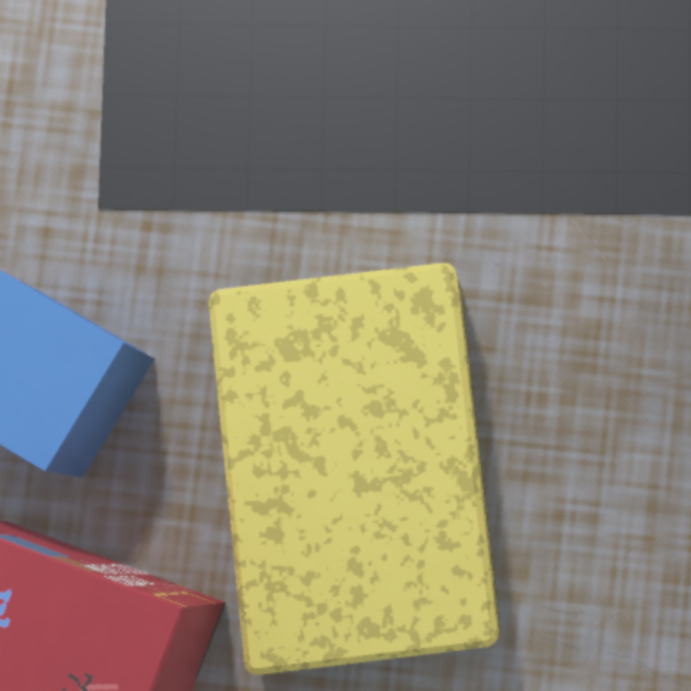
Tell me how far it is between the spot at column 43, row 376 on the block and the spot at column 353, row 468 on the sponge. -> 0.093 m.
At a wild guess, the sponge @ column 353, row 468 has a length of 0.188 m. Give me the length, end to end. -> 0.113 m.
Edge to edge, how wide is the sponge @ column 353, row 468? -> 0.075 m.
